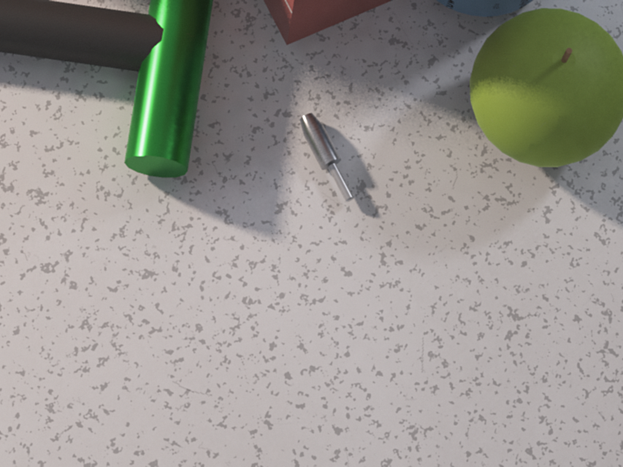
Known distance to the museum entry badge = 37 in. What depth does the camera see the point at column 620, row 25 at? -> 33.3 in
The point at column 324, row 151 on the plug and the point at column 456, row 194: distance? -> 2.4 in
